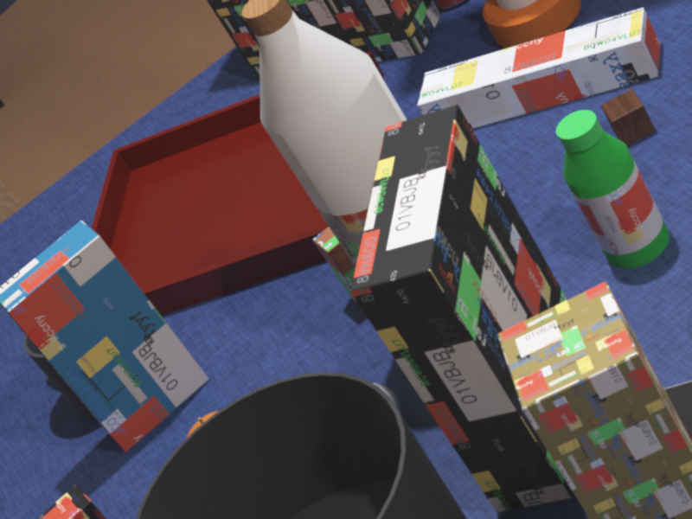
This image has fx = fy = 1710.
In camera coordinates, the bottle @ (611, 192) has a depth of 1.21 m.
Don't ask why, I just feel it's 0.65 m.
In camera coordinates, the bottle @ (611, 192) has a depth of 1.21 m.
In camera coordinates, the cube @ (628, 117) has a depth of 1.35 m.
